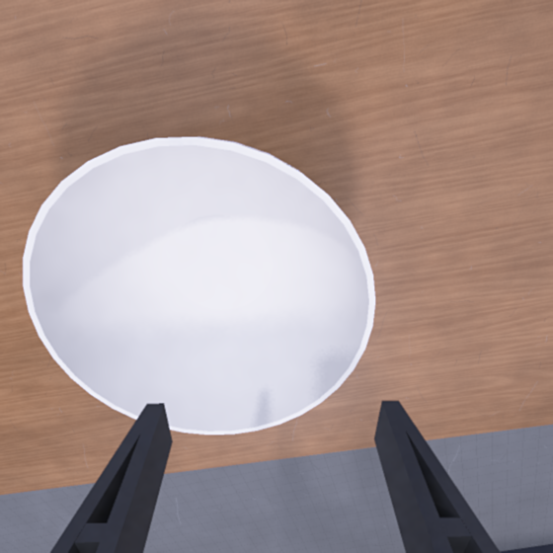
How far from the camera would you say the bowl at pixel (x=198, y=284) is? 246 mm.
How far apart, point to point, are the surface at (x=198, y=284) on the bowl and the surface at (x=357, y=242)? 124 mm.
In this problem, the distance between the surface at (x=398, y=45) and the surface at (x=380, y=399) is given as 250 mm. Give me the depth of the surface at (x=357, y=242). 161 mm.
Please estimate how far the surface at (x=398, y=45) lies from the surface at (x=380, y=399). 250 mm.
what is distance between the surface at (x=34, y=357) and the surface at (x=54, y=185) 143 mm.
